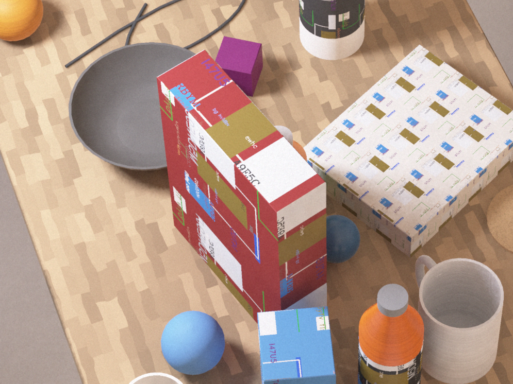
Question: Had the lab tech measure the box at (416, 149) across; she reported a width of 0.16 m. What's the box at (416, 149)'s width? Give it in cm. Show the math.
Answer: True size ≈ 16.0 cm (as stated)
No estimate is needed, so the answer is 16.0 cm.
